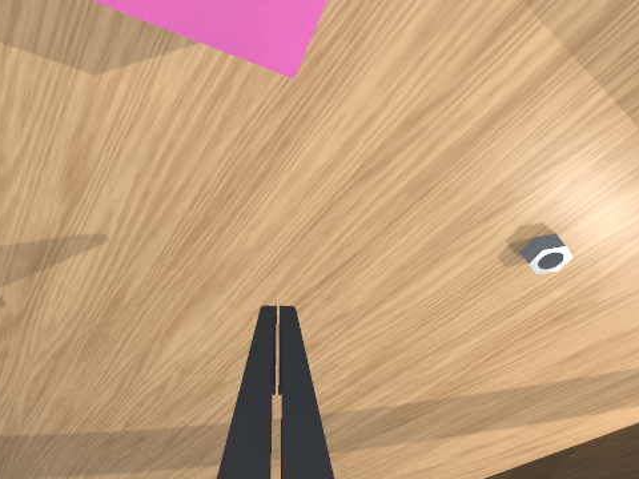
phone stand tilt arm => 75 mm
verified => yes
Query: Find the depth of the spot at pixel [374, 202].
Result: 207 mm
